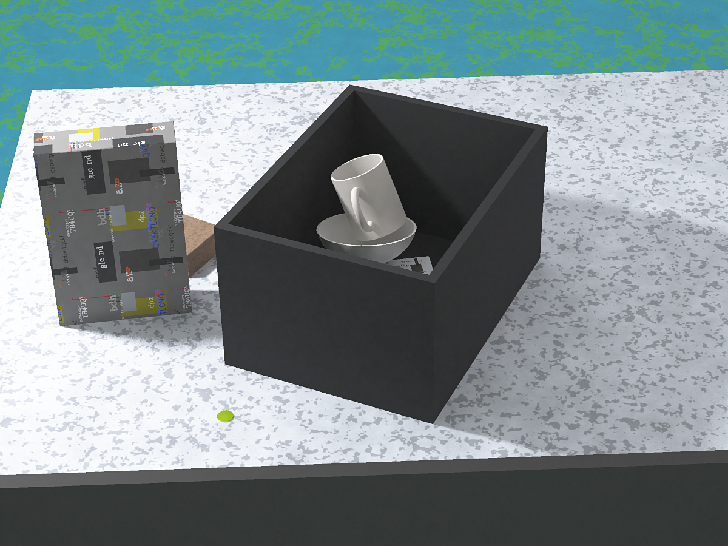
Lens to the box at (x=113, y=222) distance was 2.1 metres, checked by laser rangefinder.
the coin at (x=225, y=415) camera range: 2.02 metres
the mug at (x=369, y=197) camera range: 2.13 metres
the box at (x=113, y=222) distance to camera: 2.1 metres
